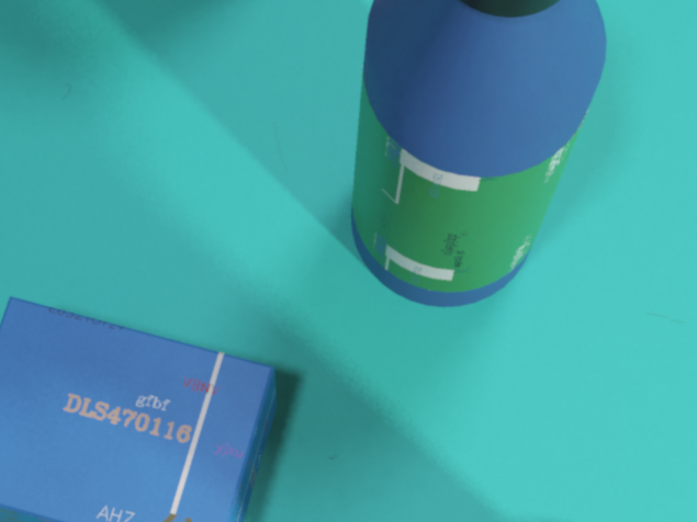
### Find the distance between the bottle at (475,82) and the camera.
about 0.344 meters

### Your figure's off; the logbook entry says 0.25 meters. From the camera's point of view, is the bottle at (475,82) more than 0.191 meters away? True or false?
true

